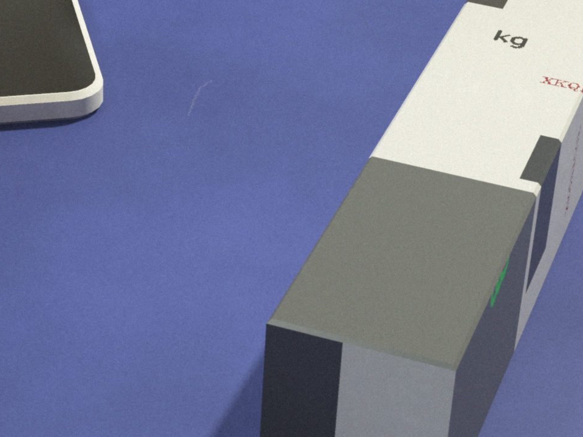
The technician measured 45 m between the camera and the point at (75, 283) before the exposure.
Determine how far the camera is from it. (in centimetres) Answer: Roughly 45 cm. The 45 m figure must have the wrong number or unit.
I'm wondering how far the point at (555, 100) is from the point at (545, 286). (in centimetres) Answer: Estimated: 4 cm.
